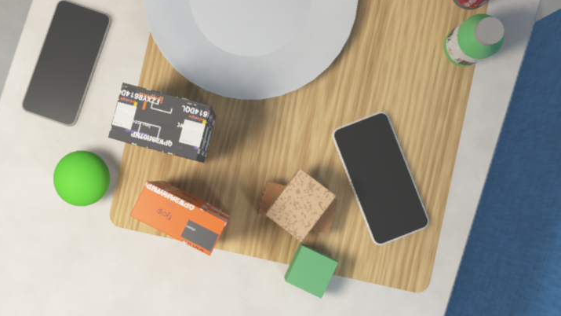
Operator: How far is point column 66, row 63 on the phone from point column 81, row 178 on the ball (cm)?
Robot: 15.6
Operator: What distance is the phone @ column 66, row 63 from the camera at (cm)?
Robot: 103.1
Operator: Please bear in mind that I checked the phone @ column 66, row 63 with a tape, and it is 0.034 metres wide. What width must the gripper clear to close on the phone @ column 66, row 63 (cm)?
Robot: 3.4
